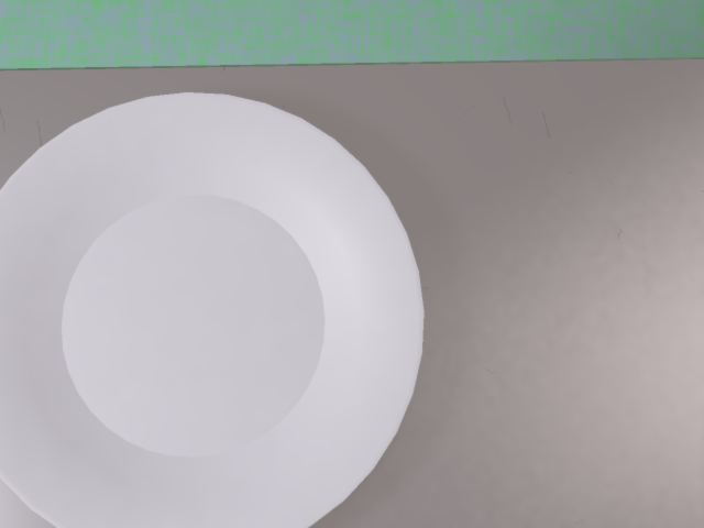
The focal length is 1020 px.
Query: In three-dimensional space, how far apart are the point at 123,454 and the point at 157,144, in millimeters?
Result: 176 mm
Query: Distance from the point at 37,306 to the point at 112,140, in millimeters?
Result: 103 mm
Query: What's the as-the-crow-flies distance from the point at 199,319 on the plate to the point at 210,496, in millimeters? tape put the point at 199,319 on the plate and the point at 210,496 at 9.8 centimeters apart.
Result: 98 mm
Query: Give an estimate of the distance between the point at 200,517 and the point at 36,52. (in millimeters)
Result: 1224 mm
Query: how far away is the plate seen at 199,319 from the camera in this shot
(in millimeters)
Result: 578 mm
